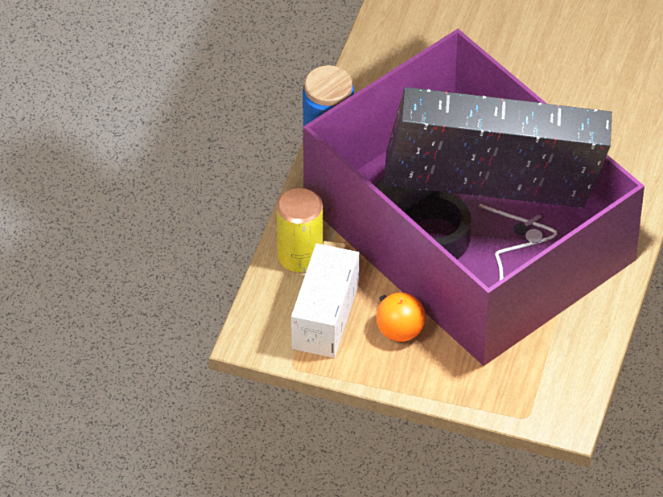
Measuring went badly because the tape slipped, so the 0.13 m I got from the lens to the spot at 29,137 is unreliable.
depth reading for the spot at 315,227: 4.68 m.
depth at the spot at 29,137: 5.72 m.
